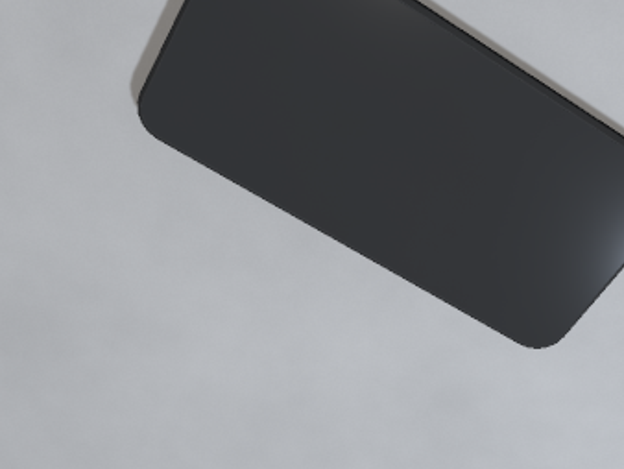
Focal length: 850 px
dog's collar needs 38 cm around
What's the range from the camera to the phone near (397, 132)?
about 25.6 cm
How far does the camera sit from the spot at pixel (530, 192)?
about 25.9 cm
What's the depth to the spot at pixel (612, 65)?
about 24.8 cm
